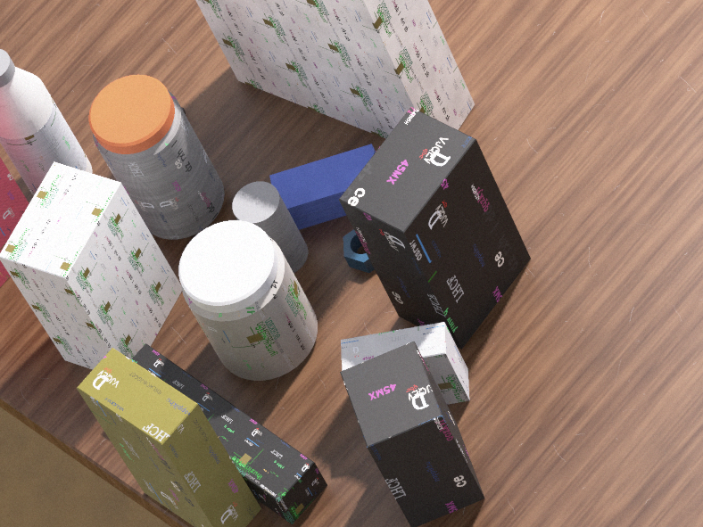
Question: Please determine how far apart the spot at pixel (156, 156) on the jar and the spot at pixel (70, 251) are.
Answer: About 0.13 m.

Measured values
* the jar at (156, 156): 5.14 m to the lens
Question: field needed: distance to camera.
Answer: 5.14 m.

